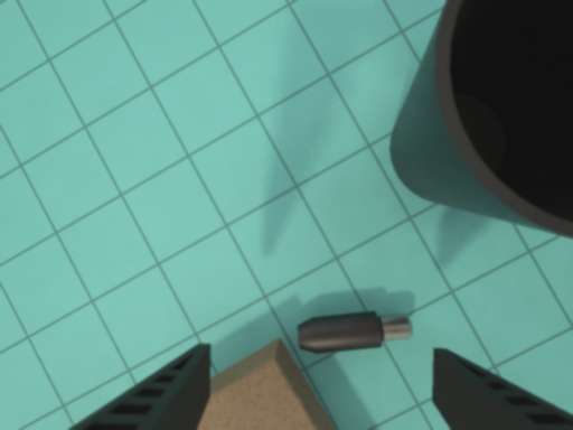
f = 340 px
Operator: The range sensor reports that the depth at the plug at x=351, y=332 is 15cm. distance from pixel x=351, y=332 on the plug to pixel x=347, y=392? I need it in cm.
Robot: The 3D distance between pixel x=351, y=332 on the plug and pixel x=347, y=392 comes to 3.9 cm.
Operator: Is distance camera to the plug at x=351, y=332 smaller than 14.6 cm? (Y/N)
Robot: N.
